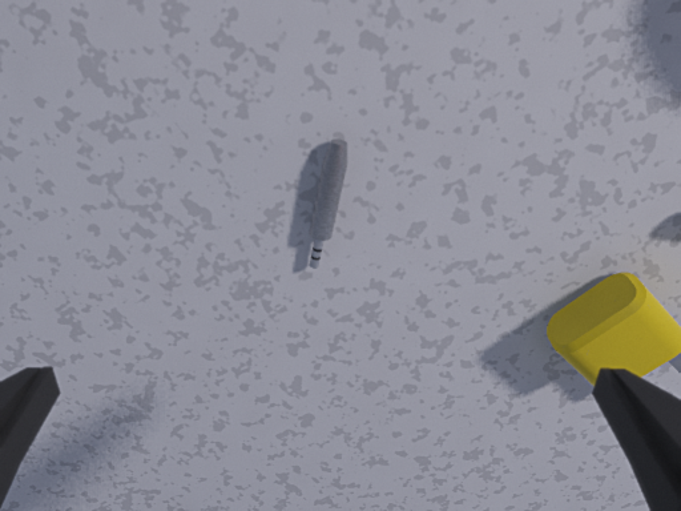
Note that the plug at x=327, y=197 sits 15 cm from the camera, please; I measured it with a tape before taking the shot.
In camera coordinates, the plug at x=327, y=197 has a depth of 15 cm.
